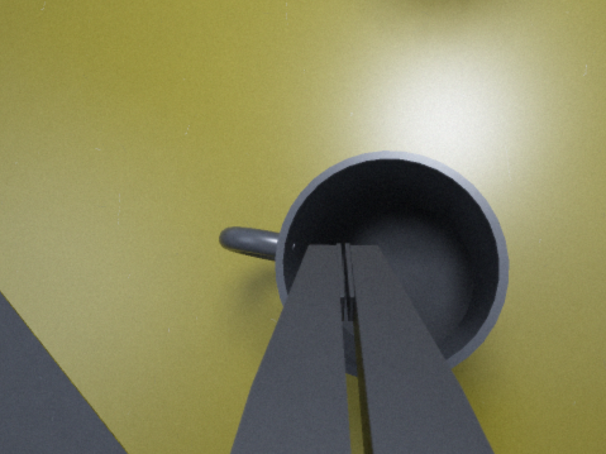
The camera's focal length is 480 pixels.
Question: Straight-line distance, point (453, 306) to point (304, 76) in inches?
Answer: 5.9 in.

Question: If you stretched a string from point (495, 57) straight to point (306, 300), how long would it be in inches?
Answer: 8 in.

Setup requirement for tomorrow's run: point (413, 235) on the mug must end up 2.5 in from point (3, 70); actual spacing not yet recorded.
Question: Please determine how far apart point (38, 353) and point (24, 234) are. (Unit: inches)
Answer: 31.5 in.

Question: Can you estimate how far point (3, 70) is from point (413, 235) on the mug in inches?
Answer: 11.9 in.

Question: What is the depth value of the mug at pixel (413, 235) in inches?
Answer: 9.6 in.

